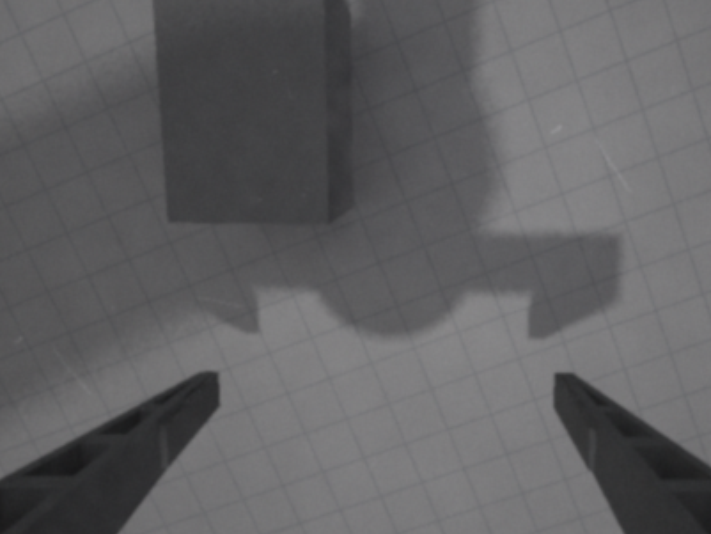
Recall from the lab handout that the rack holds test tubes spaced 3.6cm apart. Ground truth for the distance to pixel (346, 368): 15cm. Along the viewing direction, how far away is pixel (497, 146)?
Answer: 11.9cm.
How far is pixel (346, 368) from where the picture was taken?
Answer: 15cm.
